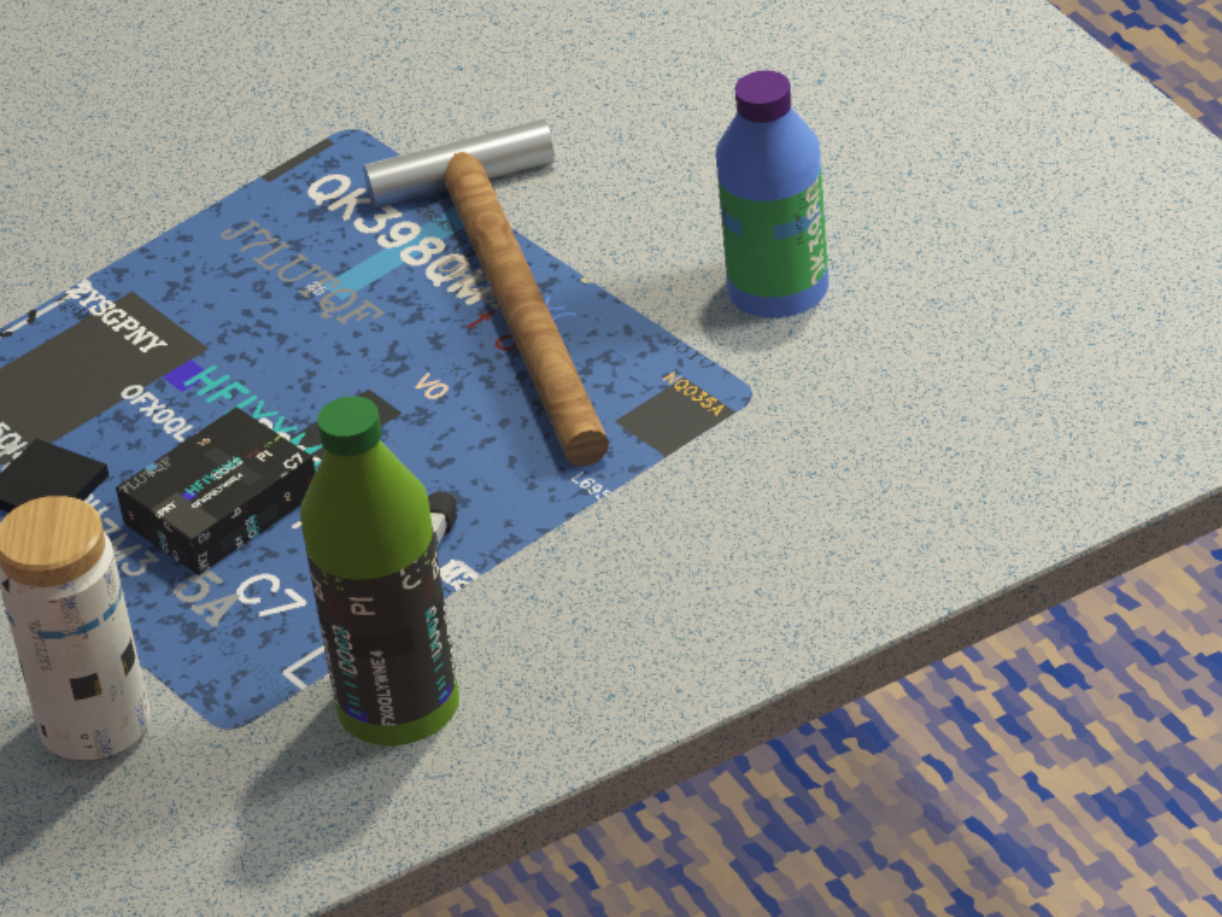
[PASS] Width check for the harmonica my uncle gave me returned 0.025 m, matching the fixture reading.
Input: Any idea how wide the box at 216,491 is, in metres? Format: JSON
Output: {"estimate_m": 0.1}
